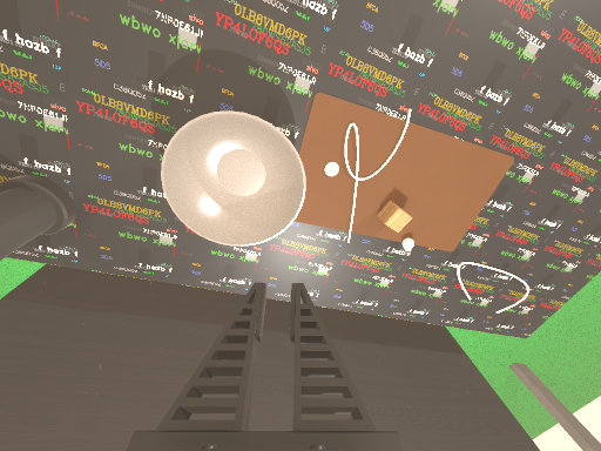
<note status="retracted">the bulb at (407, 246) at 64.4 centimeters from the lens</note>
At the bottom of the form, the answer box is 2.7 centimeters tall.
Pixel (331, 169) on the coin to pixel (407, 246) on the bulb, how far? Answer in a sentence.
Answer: I get 21.8 centimeters.
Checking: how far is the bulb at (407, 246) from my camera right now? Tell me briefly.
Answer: Approximately 46.8 centimeters.
